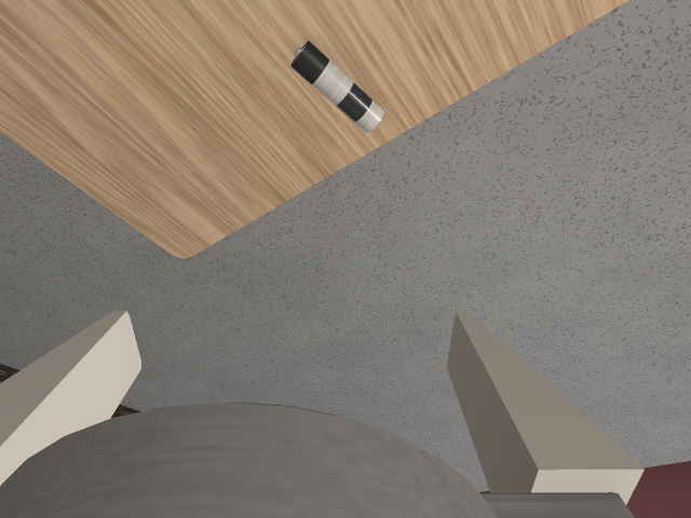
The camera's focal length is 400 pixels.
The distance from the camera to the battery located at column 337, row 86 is 19 cm.
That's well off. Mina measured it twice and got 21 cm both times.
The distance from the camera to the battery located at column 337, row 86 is 21 cm.
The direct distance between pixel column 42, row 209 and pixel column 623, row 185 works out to 43.9 cm.
